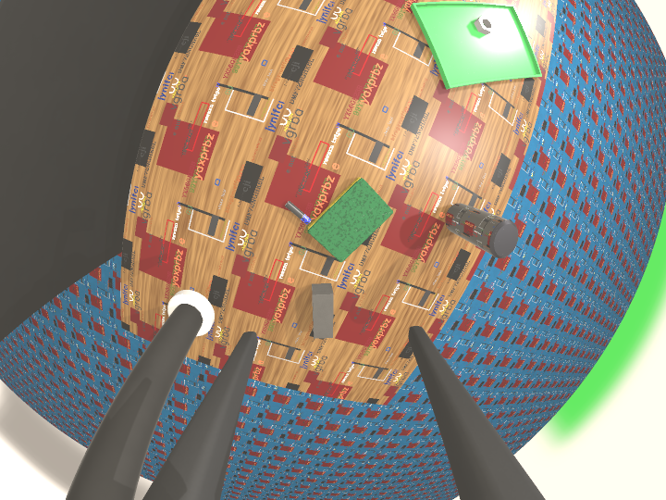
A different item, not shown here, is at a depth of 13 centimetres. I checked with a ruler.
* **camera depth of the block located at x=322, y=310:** 41 centimetres
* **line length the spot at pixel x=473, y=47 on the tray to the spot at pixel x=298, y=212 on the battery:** 42 centimetres
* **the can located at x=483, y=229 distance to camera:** 31 centimetres
